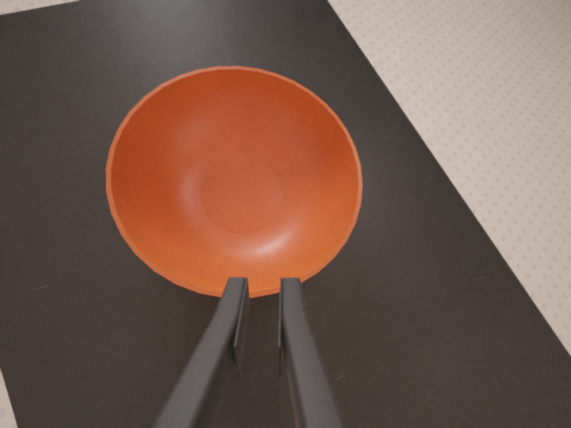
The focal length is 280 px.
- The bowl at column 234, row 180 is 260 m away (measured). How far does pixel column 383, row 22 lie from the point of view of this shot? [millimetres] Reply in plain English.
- 357mm, roughly.
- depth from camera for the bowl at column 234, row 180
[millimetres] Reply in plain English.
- About 255mm, going by the photo. Is 260 m a typo?
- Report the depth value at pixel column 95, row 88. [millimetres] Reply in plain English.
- 263mm from the camera.
